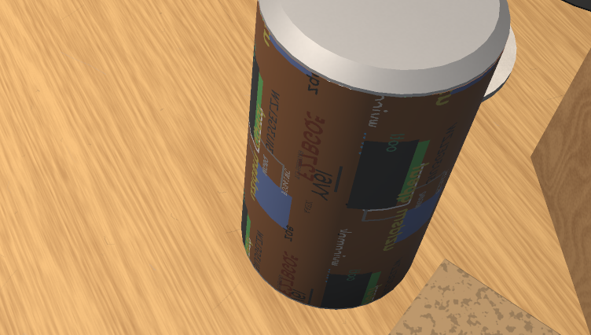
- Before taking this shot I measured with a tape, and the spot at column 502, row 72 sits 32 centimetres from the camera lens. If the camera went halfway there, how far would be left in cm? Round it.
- It works out to 16 centimetres.
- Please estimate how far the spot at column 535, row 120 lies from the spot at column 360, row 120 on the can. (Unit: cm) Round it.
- The spot at column 360, row 120 on the can and the spot at column 535, row 120 are 16 centimetres apart.
